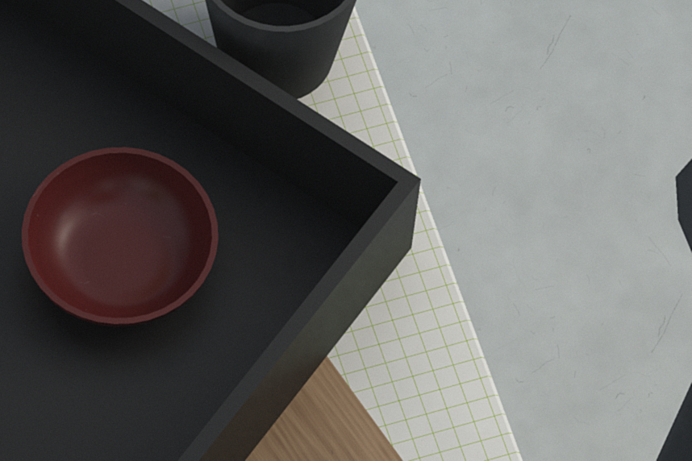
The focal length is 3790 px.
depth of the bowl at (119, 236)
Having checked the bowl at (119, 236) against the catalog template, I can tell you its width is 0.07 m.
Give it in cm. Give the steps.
Physical size ≈ 7.0 cm (from the question)
Endpoints: (22, 236), (218, 236)
Apparent size = 218 - 22 = 196 px
Distance from the camera = focal length × physical size / apparent size = 3790 × 7.0 / 196 = 135.4 cm
